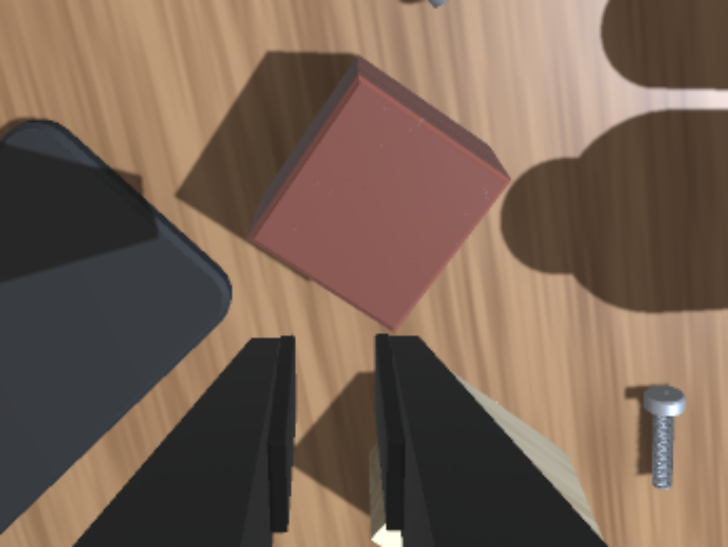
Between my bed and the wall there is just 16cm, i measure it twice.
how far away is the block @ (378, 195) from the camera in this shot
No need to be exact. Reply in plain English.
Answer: Roughly 20cm from the viewpoint.
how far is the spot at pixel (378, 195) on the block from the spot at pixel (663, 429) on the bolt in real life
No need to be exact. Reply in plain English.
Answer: Around 12cm, point to point.
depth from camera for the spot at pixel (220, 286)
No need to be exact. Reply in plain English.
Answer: Roughly 25cm.
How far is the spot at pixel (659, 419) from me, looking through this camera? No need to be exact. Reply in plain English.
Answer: 26cm.
